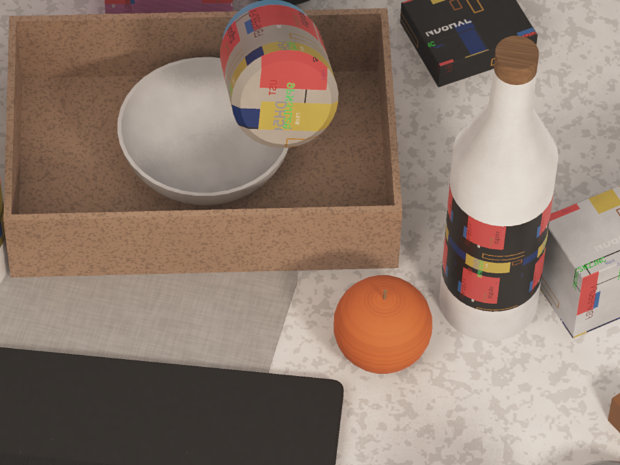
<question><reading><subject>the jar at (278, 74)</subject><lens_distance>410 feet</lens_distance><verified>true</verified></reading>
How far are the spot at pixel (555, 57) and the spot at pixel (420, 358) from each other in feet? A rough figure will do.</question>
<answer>1 foot</answer>
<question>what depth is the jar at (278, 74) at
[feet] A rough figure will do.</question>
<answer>I think there's been a mix-up: it looks like 7 feet, not 410 feet.</answer>
